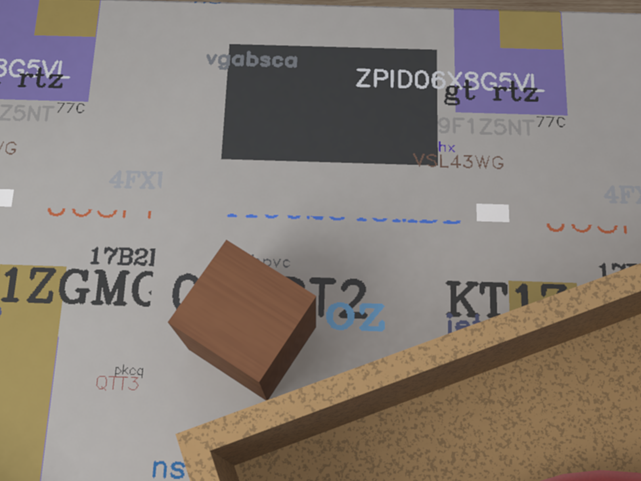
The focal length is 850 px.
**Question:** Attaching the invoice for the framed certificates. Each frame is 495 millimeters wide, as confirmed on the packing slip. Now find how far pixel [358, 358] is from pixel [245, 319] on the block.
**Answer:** 60 millimeters

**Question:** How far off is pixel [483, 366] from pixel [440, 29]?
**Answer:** 148 millimeters

